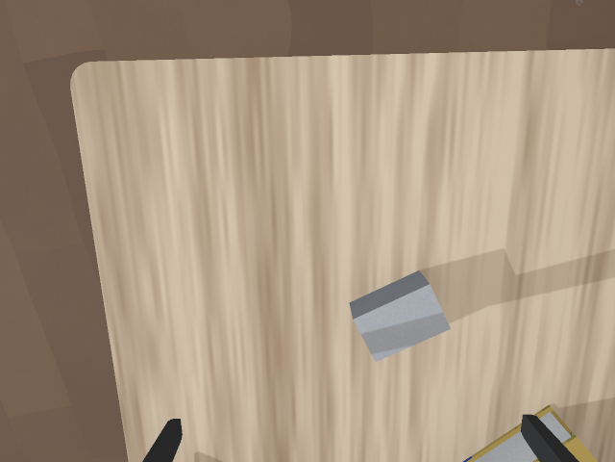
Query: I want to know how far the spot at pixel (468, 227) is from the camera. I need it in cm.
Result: approximately 14.5 cm
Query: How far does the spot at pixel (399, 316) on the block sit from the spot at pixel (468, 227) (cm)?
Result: approximately 4.1 cm
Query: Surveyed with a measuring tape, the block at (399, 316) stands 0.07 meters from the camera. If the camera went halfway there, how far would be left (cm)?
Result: 3.5 cm
